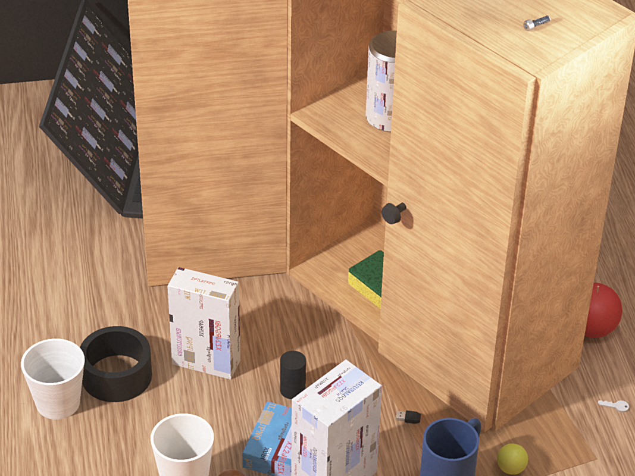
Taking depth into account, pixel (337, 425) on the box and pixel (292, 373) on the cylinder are 0.22 meters apart.
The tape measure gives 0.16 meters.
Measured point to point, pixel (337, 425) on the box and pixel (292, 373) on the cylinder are 0.16 meters apart.
